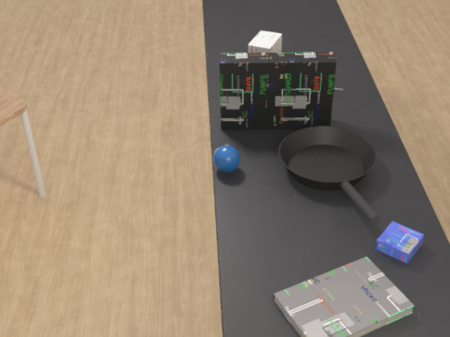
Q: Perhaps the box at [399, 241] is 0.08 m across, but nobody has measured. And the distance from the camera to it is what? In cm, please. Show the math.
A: Actual size ≈ 7.9 cm
Endpoints: (382, 233), (417, 249)
Apparent size = √((417 − 382)² + (249 − 233)²) = 38 px
Focal length ≈ 670 px
Depth = focal length × actual size ÷ apparent size = 670 × 7.9 ÷ 38 = 139.3 cm
